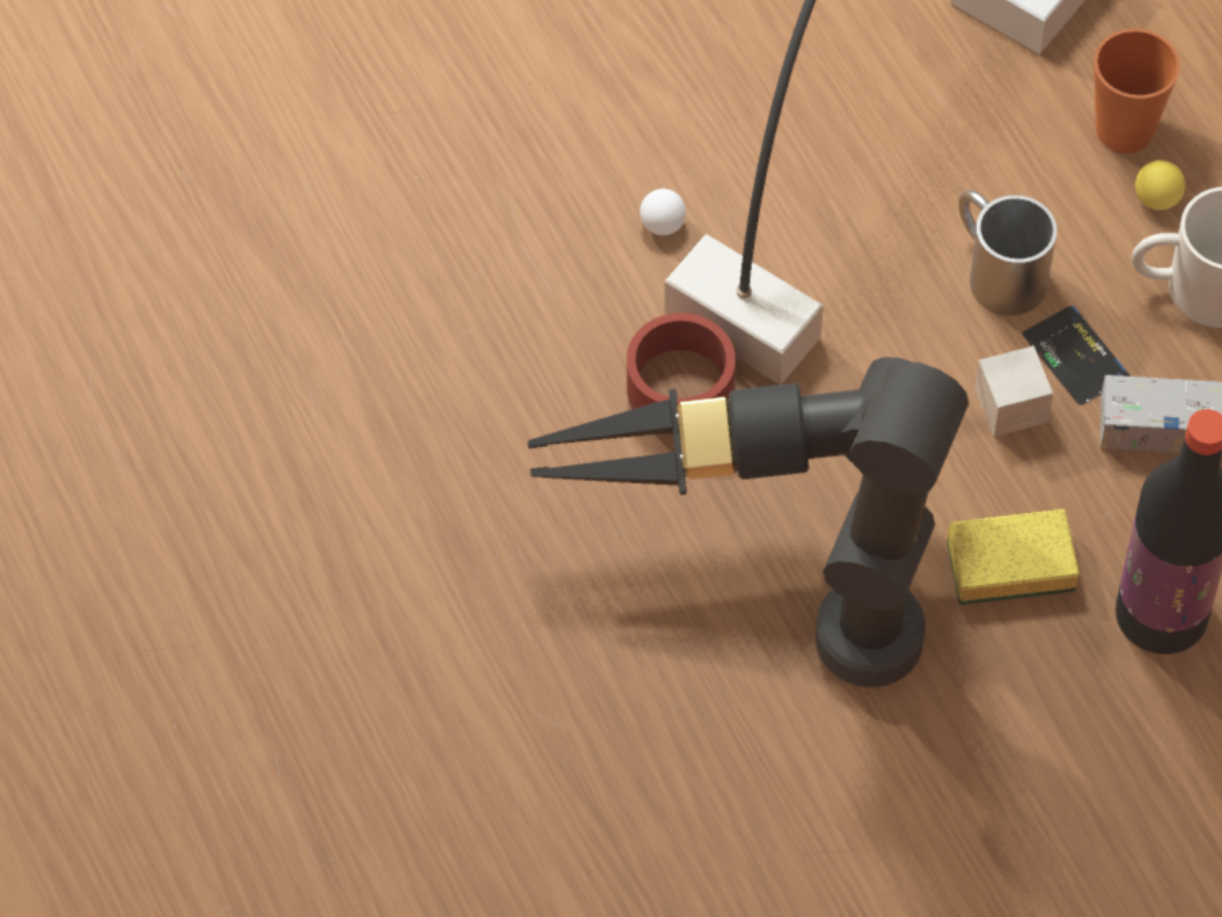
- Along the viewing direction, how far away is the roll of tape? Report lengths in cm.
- approx. 322 centimeters
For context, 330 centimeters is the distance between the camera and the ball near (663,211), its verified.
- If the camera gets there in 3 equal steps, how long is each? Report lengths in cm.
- 110 centimeters
